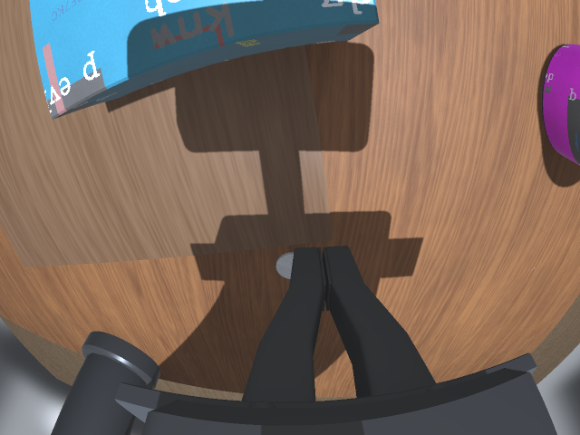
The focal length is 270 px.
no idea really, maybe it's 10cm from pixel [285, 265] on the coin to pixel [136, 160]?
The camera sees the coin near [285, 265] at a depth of 14cm.
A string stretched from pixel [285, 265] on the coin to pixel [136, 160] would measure 9cm.
